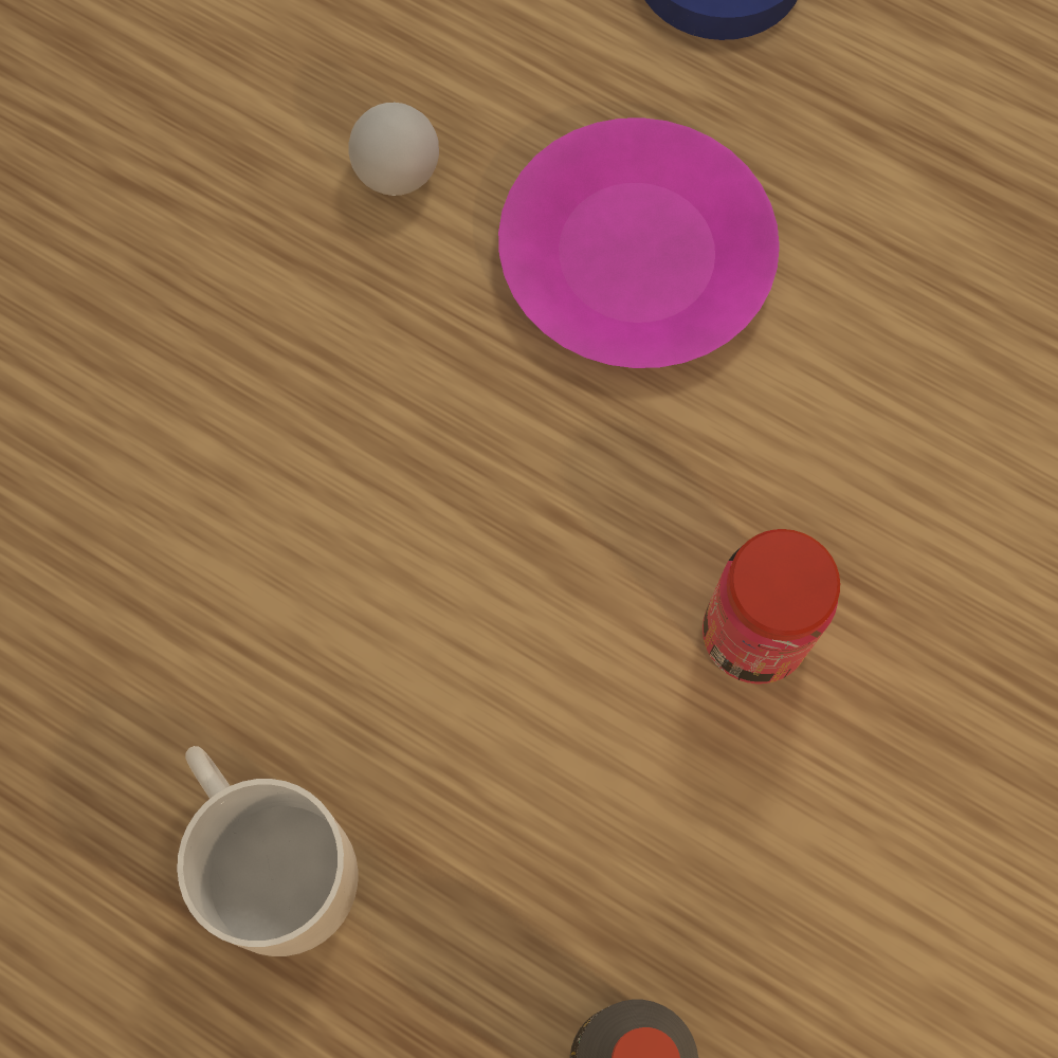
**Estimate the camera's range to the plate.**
Along the camera's viewing axis, the plate is 1 m out.

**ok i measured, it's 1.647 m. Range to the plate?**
Relative to the camera, the plate sits at a depth of 1.647 m.

